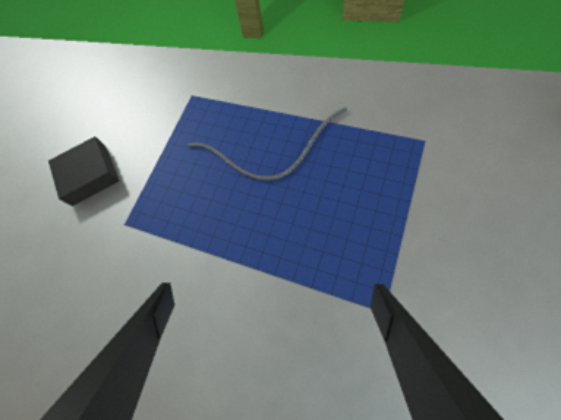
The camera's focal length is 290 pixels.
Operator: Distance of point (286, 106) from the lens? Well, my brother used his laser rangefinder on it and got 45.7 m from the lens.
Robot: 45.7 m can't be right. It looks like about 45.7cm.
